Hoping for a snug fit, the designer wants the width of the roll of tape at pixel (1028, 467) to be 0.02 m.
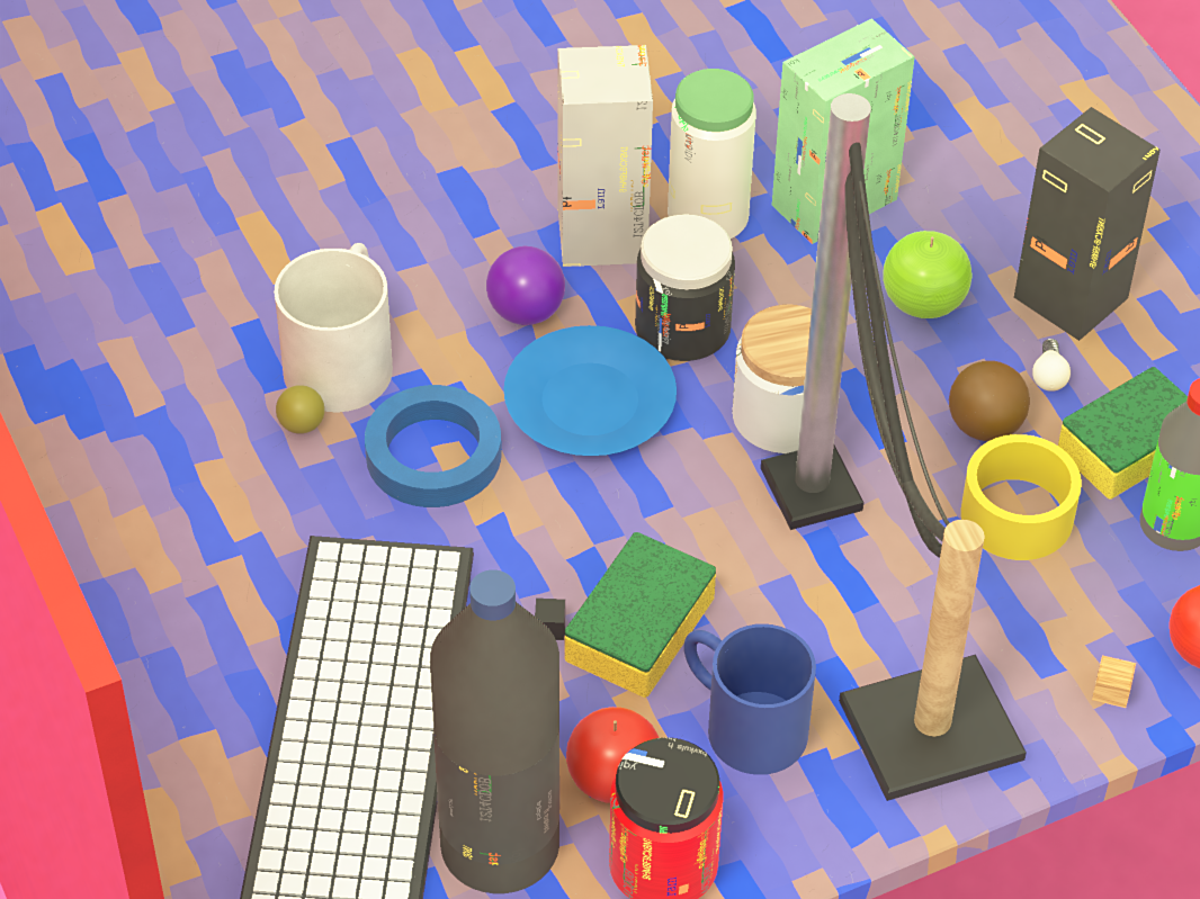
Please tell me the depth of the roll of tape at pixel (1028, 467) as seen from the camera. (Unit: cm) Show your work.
Actual span ≈ 8.9 cm
Edge pixels: (965, 488), (1076, 506)
Span in pixels = √((1076 − 965)² + (506 − 488)²) = 112 px
Focal length ≈ 2960 px
Depth = focal length × actual span ÷ span in pixels = 2960 × 8.9 ÷ 112 = 235.2 cm
